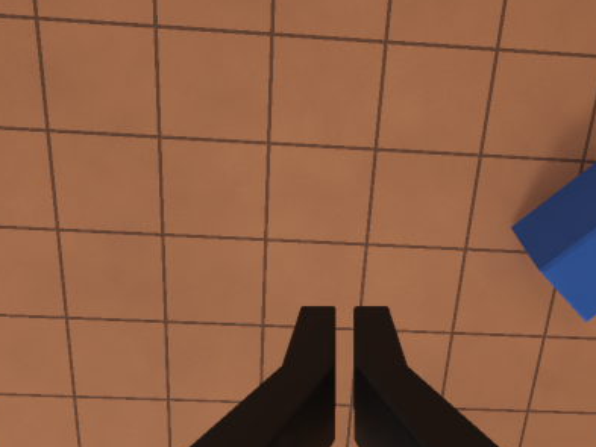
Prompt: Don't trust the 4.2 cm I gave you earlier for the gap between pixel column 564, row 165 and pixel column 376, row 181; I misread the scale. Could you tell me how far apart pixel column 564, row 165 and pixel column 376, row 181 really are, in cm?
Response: The straight-line distance between pixel column 564, row 165 and pixel column 376, row 181 is 5.5 cm.

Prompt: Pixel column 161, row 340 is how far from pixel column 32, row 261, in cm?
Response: Pixel column 32, row 261 and pixel column 161, row 340 are 4.5 cm apart.

